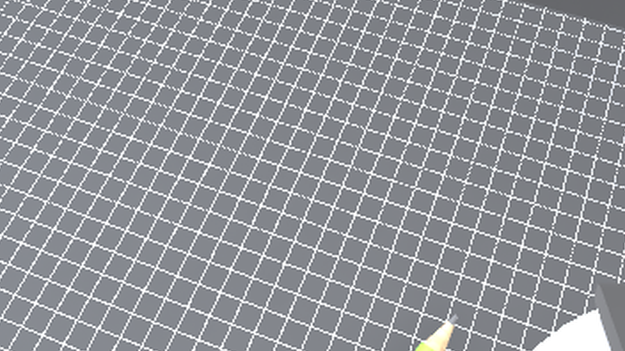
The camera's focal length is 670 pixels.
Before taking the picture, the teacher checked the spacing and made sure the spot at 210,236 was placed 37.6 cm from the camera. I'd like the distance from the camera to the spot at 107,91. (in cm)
Approx. 42.1 cm.
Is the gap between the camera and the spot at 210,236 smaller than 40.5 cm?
Yes.
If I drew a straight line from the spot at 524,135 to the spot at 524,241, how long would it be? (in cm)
Approx. 6.4 cm.
